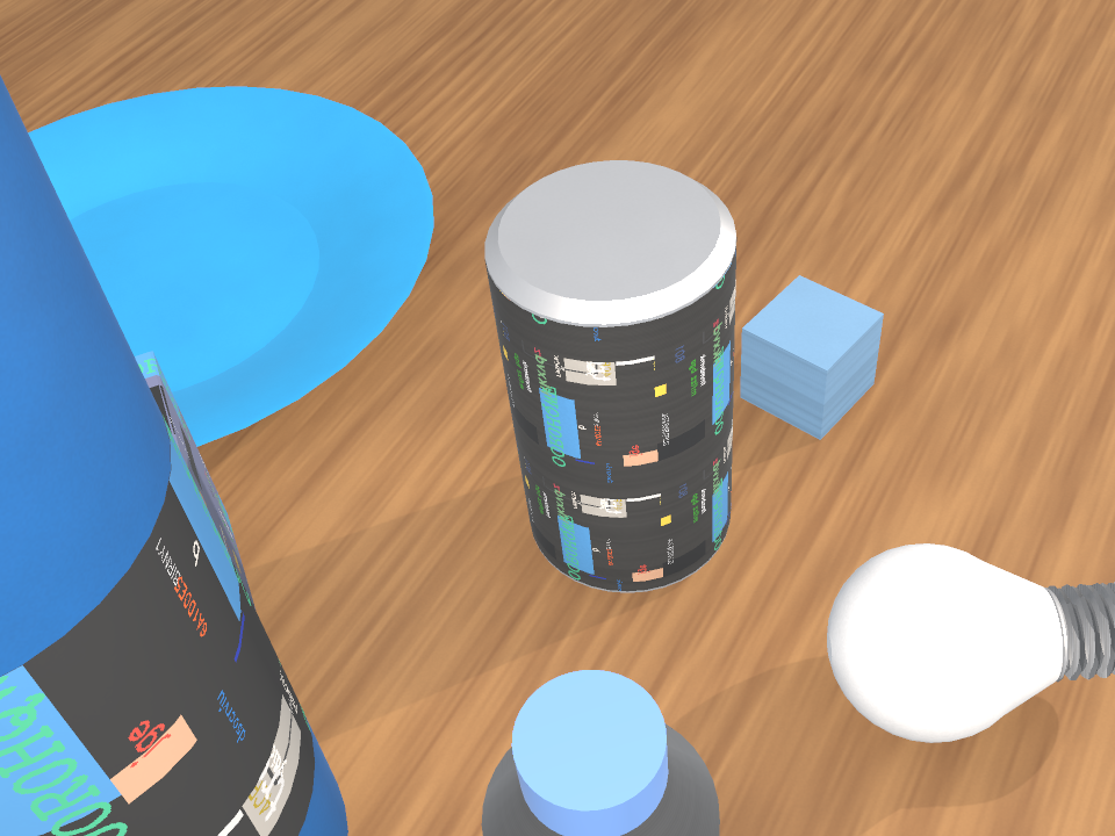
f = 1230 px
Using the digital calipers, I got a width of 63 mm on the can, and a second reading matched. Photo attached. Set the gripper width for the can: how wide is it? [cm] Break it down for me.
Actual span ≈ 6.3 cm (from the question)
So the width is 6.3 cm.
